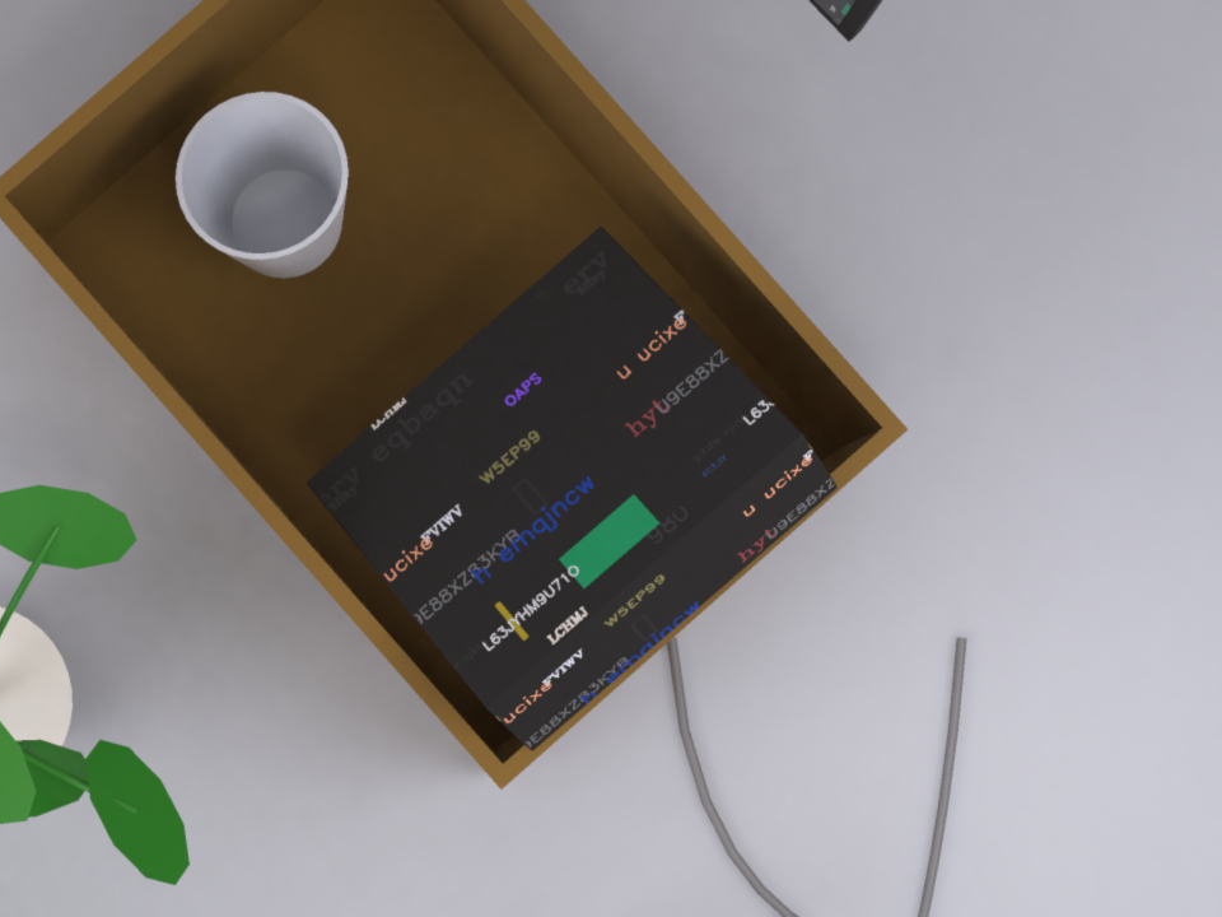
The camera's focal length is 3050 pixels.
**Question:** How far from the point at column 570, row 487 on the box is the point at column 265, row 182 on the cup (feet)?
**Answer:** 0.9 feet

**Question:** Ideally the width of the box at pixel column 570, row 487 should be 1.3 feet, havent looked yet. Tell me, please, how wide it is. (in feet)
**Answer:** 0.6 feet

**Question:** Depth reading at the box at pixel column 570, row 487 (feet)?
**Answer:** 4.7 feet

